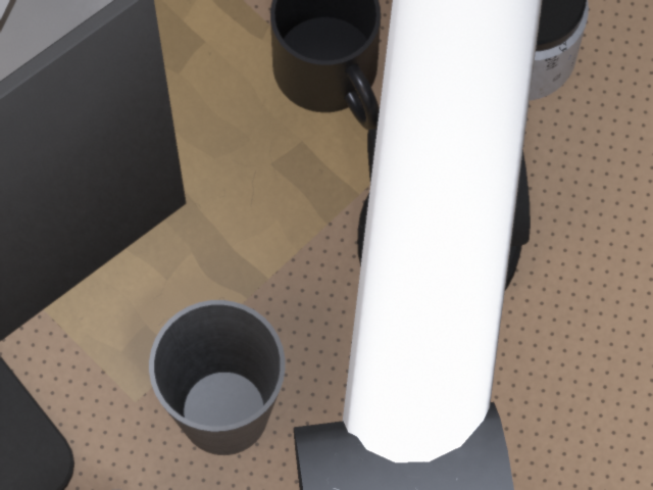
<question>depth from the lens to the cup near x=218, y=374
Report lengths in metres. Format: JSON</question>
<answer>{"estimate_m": 1.5}</answer>
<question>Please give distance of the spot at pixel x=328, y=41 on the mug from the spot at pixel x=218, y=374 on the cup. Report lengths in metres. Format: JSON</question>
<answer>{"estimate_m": 0.25}</answer>
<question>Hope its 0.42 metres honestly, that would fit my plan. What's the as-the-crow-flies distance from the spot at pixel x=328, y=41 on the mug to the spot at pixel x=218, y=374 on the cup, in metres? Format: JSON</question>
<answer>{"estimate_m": 0.25}</answer>
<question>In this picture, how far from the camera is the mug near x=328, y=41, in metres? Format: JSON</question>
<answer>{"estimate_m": 1.58}</answer>
